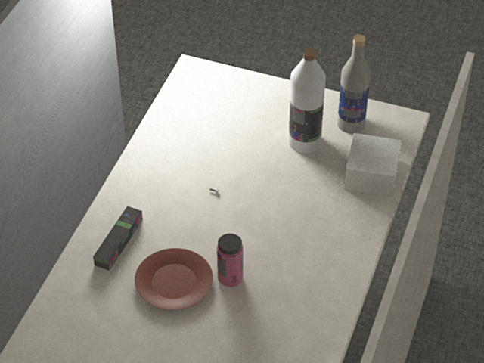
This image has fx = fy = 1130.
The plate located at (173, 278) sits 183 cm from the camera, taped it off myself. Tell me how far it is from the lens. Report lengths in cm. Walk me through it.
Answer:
Depth ≈ 183.0 cm, as given
No estimate is needed, so the answer is 183.0 cm.
